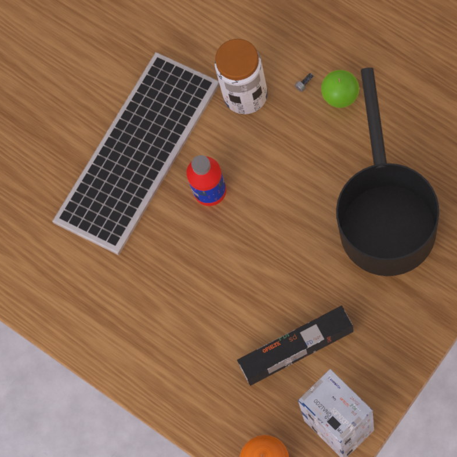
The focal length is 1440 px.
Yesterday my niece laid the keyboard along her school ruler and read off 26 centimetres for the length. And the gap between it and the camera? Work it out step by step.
Real span ≈ 26.0 cm, as given
Edges: (85, 238), (187, 66)
Apparent span = √((187 - 85)² + (238 - 66)²) = 200 px
Distance from the camera = focal length · real span / apparent span = 1440 · 26.0 / 200 = 187.2 cm
